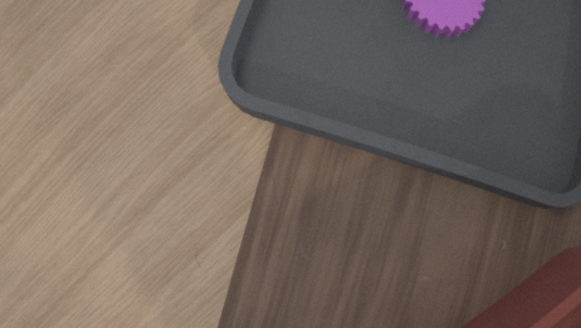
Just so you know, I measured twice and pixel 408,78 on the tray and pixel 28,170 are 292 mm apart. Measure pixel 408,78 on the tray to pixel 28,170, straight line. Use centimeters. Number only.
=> 29.2
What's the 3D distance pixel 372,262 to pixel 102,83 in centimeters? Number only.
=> 23.5
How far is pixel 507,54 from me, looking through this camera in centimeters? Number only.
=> 32.4
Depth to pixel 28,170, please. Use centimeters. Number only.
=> 33.6
